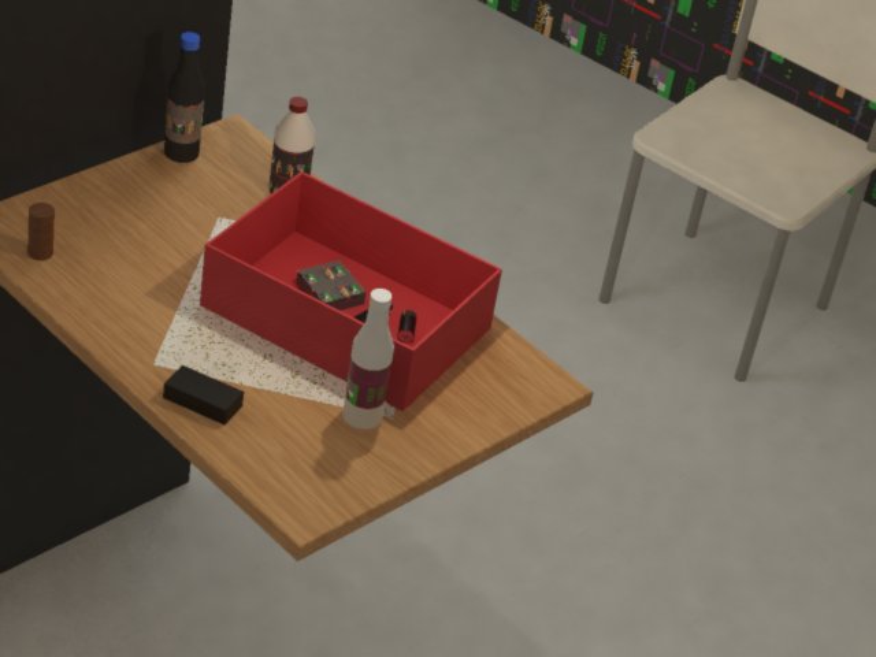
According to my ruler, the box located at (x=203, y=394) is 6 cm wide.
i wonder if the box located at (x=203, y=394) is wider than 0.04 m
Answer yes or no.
Yes.
